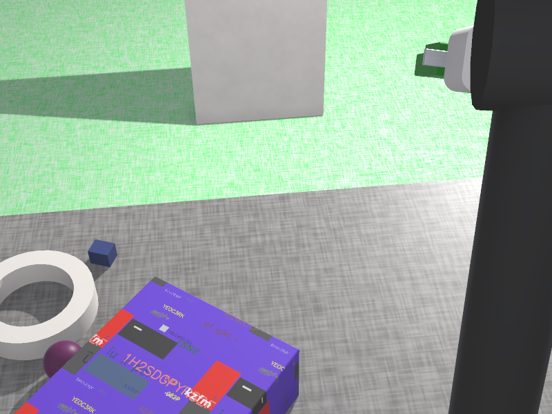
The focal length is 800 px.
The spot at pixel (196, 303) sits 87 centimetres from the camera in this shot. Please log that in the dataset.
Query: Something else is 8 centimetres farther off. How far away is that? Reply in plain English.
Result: It works out to 95 centimetres.
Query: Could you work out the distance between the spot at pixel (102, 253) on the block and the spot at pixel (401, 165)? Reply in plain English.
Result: Straight line: 171 centimetres.
